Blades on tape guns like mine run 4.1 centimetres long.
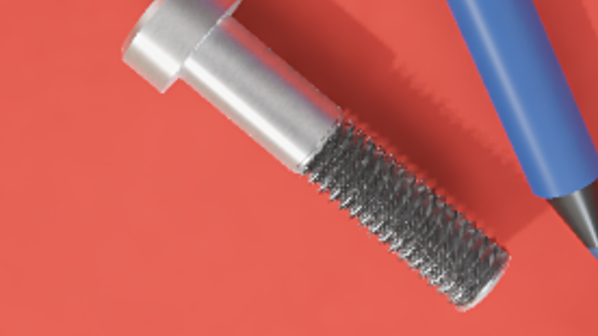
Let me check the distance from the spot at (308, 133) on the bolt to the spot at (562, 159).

about 4.6 centimetres

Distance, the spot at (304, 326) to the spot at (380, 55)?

about 7.1 centimetres

